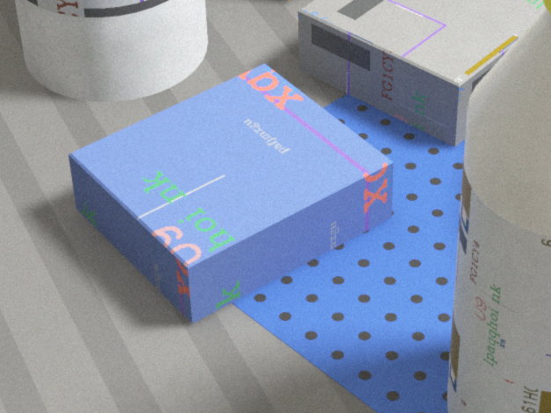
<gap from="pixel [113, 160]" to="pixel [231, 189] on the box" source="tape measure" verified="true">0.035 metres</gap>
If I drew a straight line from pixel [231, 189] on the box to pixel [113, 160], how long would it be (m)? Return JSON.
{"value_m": 0.035}
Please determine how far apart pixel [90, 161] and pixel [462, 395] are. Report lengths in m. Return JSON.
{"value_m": 0.124}
